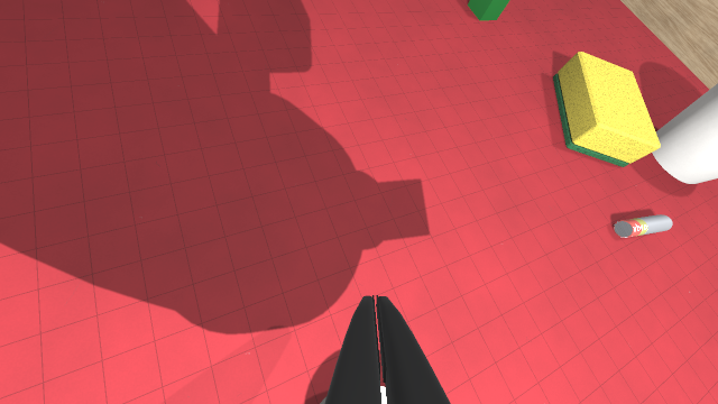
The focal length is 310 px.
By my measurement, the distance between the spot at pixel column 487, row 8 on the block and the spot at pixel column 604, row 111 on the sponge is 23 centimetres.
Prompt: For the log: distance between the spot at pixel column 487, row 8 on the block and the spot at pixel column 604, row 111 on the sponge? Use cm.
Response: In the real scene, the spot at pixel column 487, row 8 on the block and the spot at pixel column 604, row 111 on the sponge are separated by 23 centimetres, point to point.

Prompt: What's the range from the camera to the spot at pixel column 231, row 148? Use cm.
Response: Relative to the camera, the spot at pixel column 231, row 148 sits at a depth of 27.6 centimetres.

